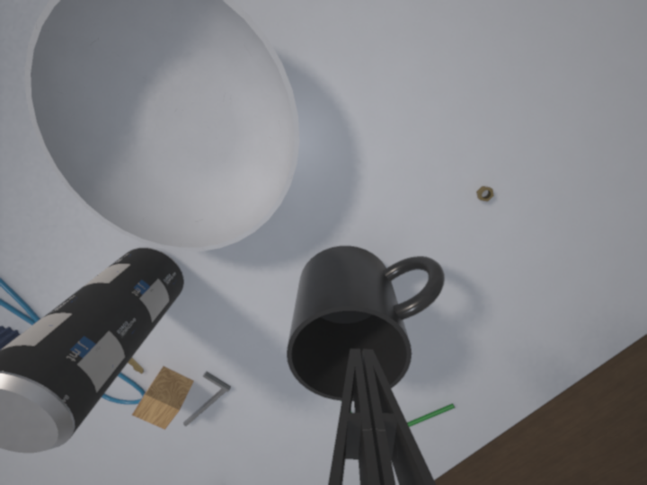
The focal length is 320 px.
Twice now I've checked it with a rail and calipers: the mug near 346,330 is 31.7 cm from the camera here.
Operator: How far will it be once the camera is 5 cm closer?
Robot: 26.7 cm.
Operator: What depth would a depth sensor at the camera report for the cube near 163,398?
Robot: Approximately 33.9 cm.
